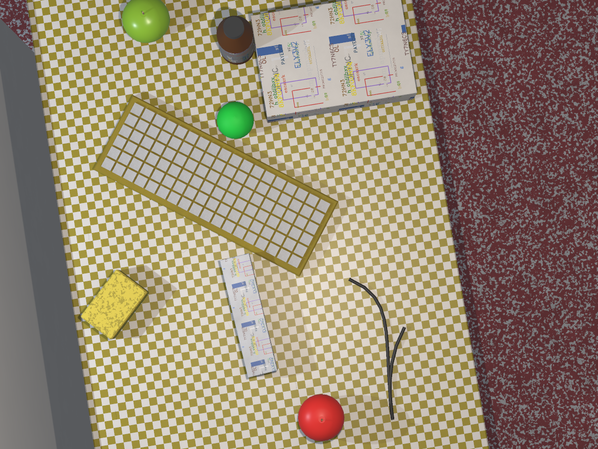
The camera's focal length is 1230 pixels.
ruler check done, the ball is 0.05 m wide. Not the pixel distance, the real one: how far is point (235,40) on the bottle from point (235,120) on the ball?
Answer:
0.12 m
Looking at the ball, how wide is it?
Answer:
0.05 m
